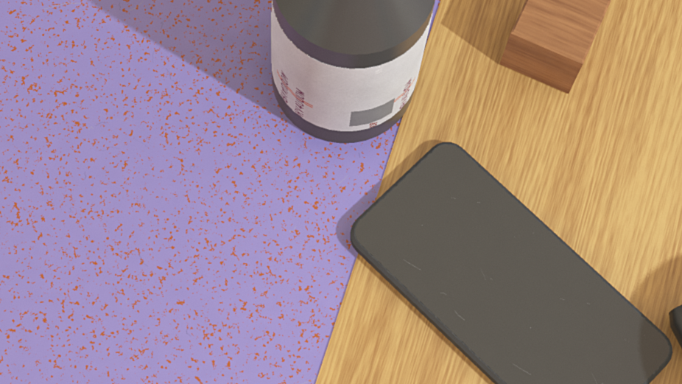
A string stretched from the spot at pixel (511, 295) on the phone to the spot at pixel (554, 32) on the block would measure 12 cm.
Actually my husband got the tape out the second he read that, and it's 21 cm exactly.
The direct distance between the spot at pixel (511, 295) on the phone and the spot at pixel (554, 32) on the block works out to 21 cm.
